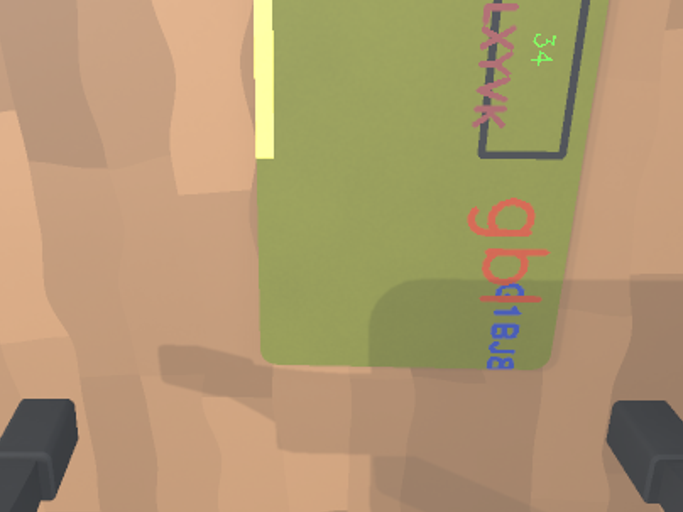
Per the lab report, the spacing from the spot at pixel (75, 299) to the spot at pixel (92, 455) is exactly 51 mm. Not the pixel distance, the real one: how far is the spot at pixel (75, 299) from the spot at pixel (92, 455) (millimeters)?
51 mm
